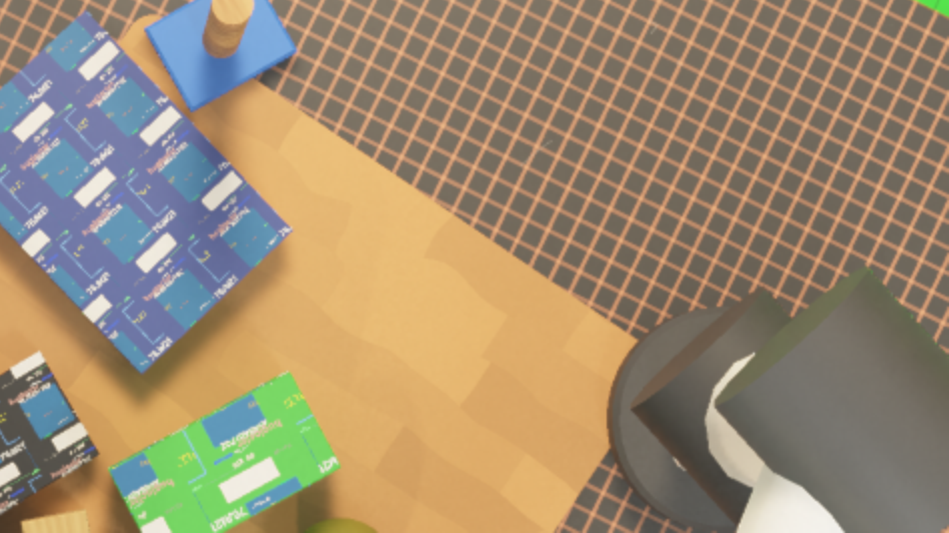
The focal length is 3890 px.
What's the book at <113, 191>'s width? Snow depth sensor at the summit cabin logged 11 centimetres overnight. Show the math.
Depth ~ 233.6 cm
Edges: (37, 263), (188, 120)
Apparent size = sqrt((188 - 37)**2 + (263 - 120)**2) = 208 px
Actual size = depth * apparent size / focal length = 233.6 * 208 / 3890 = 12.5 cm
